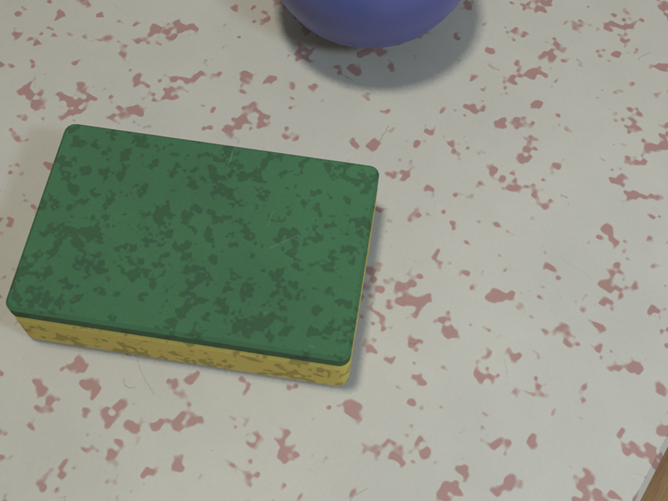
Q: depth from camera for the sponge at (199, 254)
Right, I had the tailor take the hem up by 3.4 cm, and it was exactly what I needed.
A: The sponge at (199, 254) sits 26.6 cm from the camera.
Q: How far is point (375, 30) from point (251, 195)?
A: As the crow flies, point (375, 30) to point (251, 195) is 6.8 cm.
